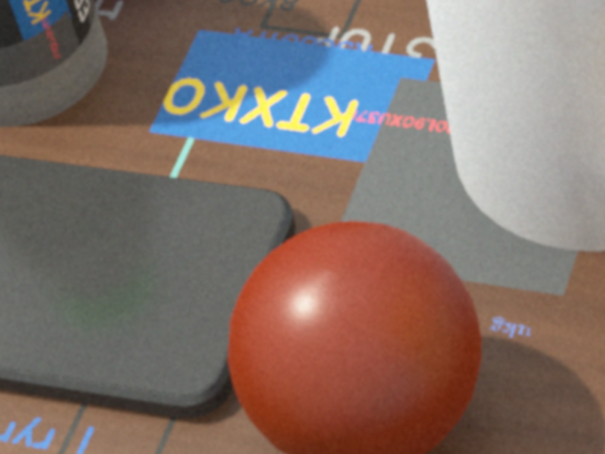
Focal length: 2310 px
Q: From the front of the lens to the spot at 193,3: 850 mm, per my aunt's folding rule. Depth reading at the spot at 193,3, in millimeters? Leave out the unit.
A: 850
